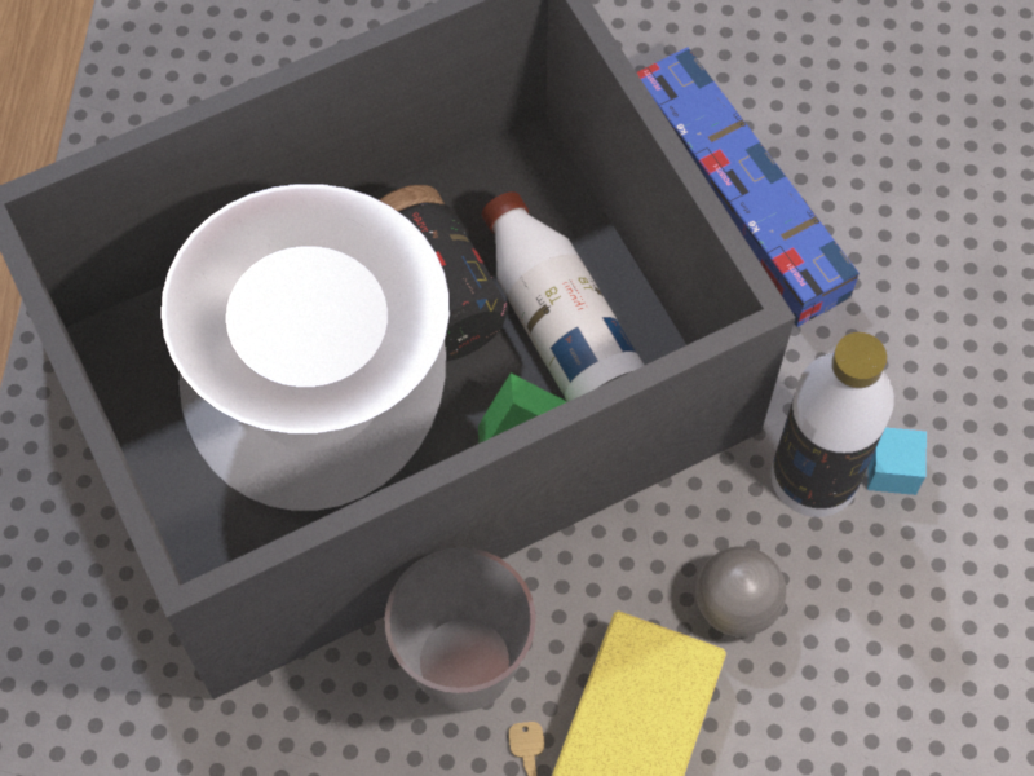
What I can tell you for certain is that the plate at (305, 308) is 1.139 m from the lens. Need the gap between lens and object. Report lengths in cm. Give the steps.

Depth = 113.9 cm, as given
No estimate is needed, so the answer is 113.9 cm.
